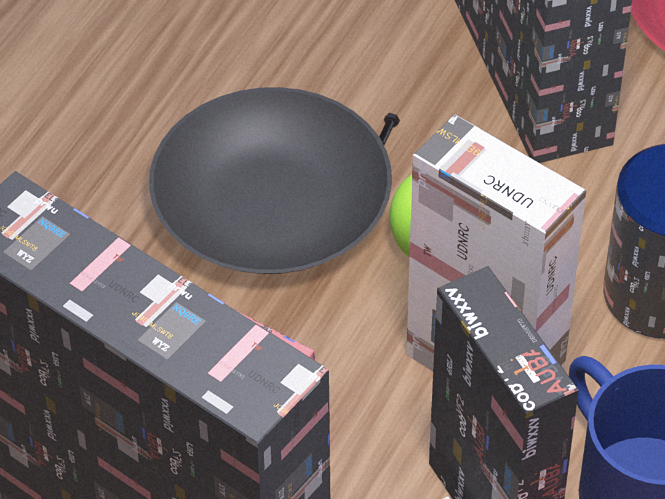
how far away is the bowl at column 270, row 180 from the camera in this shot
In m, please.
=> 1.59 metres
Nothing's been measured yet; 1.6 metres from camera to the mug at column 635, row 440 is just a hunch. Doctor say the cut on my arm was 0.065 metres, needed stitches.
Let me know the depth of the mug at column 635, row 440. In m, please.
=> 1.46 metres
